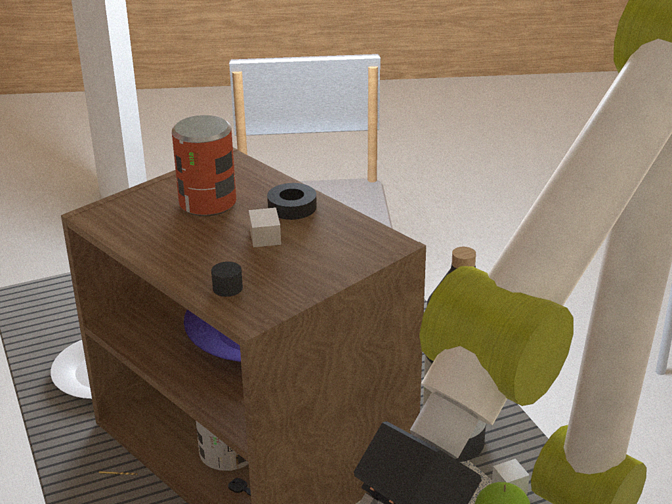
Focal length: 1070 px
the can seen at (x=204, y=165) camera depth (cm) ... 132.1
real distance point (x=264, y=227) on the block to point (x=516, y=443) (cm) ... 50.1
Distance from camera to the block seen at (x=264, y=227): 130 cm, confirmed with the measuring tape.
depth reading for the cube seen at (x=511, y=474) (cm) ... 141.8
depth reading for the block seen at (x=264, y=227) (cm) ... 130
